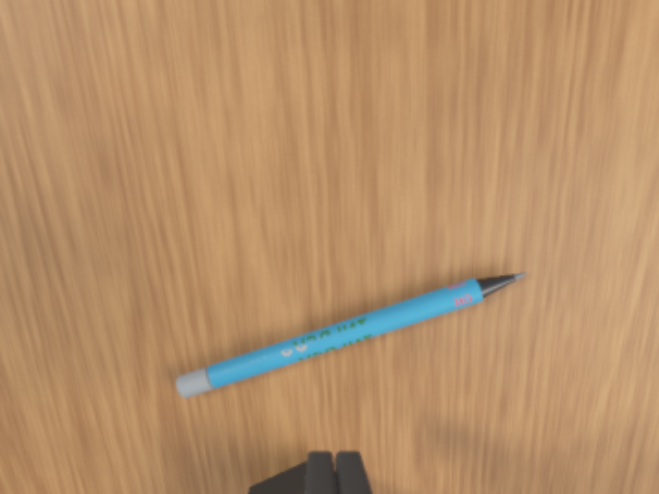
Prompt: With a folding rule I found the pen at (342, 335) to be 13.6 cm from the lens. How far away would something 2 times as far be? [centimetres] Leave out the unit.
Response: 27.2

